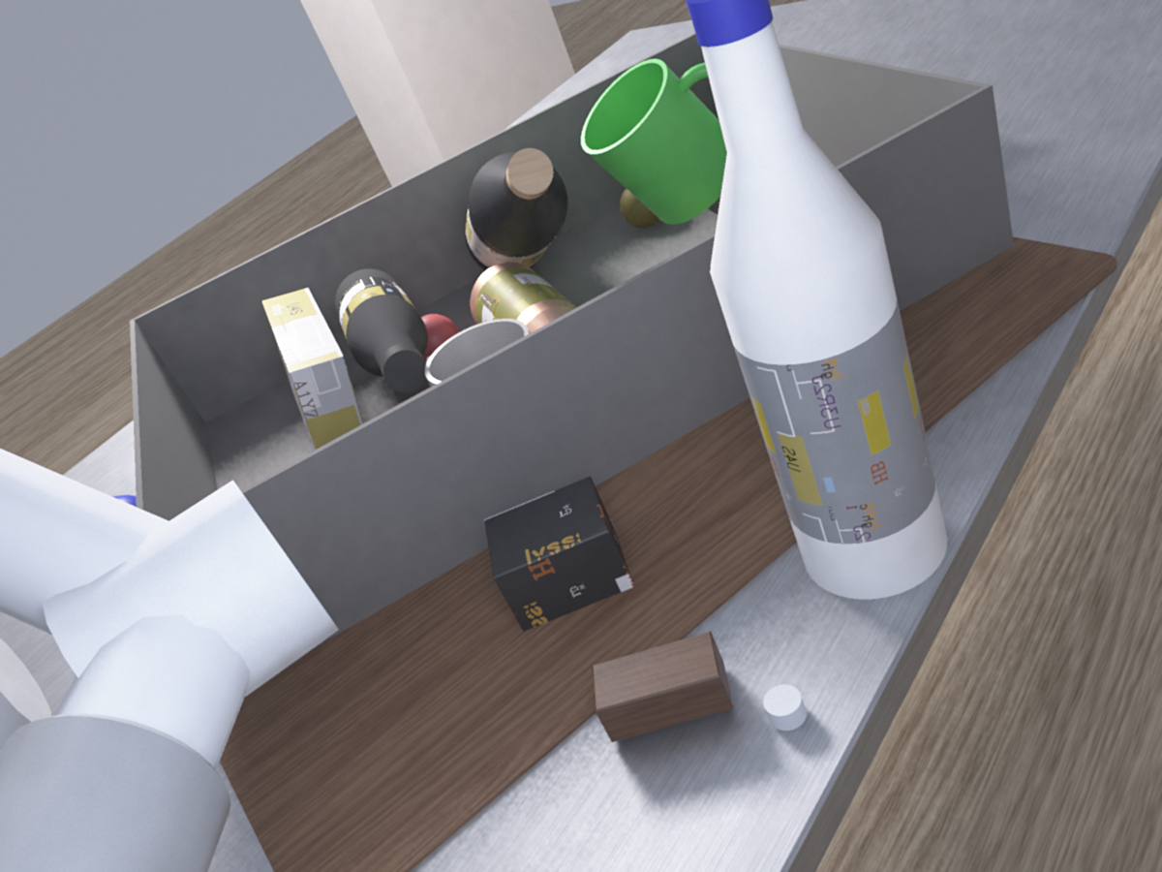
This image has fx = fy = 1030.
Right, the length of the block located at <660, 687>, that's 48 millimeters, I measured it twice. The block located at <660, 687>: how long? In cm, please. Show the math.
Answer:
True size = 4.8 cm (from the question)
No estimate is needed, so the answer is 4.8 cm.
